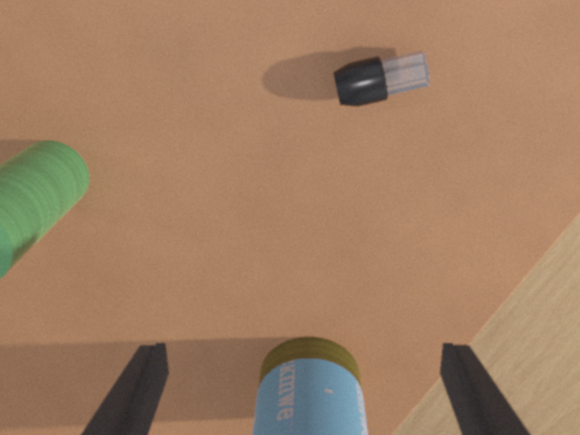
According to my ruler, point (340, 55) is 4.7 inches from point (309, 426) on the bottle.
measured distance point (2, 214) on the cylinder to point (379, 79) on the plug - 4.4 inches.
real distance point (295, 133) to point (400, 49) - 1.7 inches.
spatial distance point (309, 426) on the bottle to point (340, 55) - 4.7 inches.
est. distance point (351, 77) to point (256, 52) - 1.3 inches.
